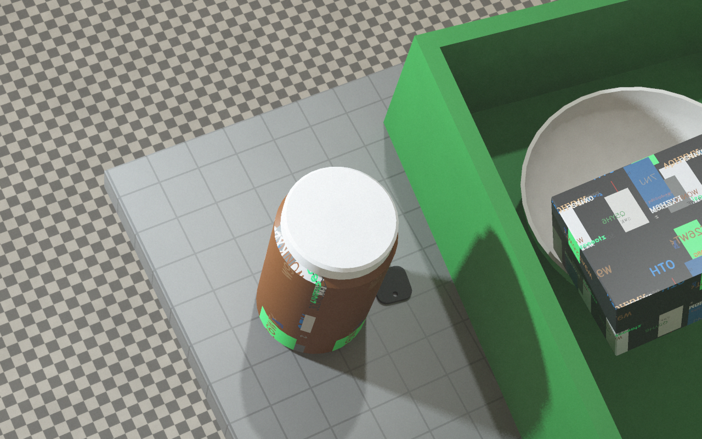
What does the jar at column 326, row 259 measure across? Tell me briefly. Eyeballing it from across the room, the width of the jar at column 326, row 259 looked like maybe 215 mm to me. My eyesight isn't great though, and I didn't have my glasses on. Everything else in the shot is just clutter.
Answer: It's about 76 mm across.
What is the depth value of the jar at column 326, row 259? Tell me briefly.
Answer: Close to 852 mm.
